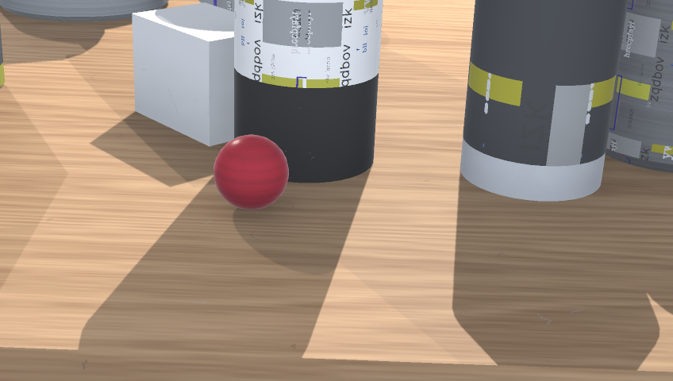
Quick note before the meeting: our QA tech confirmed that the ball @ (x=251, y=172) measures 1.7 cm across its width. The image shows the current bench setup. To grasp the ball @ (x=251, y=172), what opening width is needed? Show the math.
Physical span = 1.7 cm, as given
So the width is 1.7 cm.
